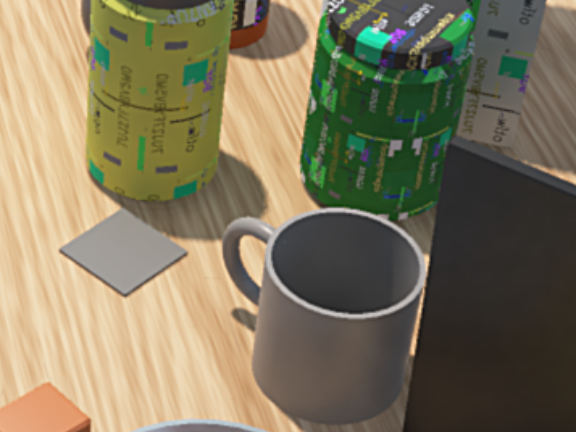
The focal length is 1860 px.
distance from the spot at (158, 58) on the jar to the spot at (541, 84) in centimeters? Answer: Roughly 31.2 cm.
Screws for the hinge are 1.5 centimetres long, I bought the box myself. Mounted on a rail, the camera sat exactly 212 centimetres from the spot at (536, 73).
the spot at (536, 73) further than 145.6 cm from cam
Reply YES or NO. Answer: YES.
